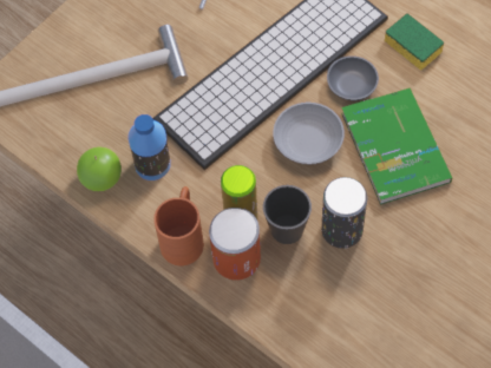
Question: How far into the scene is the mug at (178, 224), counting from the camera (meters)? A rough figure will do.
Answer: 1.8 meters, roughly.

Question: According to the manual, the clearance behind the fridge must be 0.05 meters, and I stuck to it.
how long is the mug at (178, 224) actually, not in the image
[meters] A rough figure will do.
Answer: It comes to about 0.1 meters.

